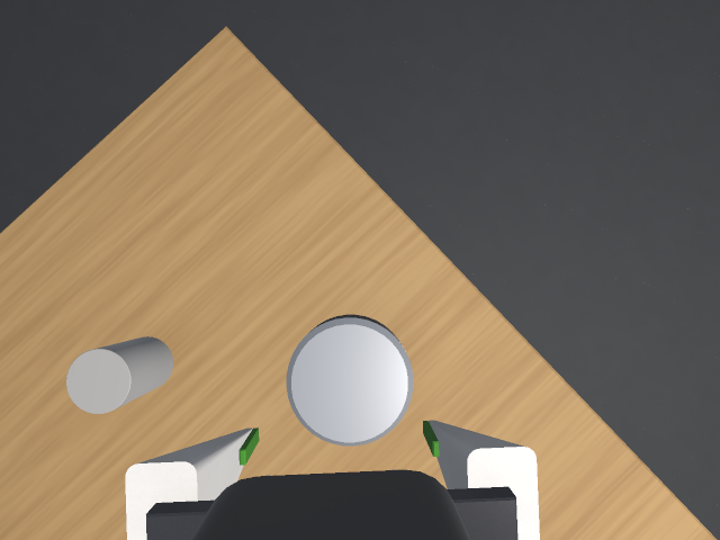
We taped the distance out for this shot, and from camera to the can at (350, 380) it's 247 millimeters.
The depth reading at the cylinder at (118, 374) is 230 millimeters.
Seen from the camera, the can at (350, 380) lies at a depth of 247 millimeters.
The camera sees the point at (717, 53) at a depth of 979 millimeters.
